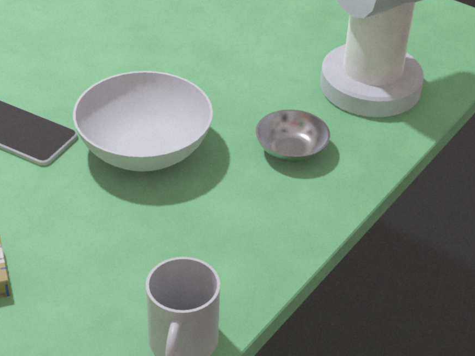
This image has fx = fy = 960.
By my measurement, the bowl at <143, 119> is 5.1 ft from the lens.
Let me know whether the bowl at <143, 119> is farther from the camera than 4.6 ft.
Yes.

